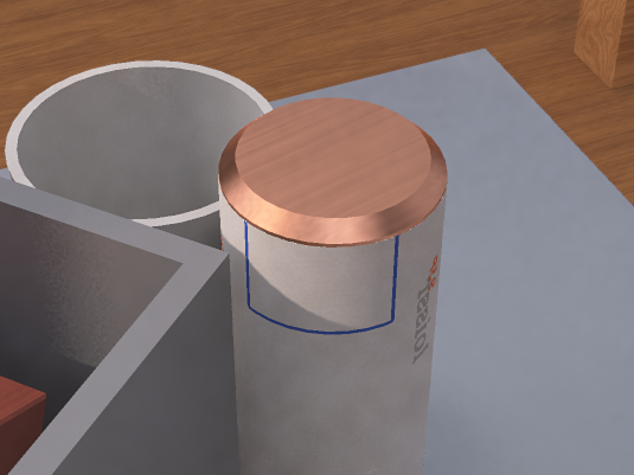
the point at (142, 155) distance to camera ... 422 millimetres.
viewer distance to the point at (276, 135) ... 338 millimetres.
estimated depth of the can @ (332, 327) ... 332 millimetres.
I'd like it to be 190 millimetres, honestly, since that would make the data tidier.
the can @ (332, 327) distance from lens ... 332 millimetres.
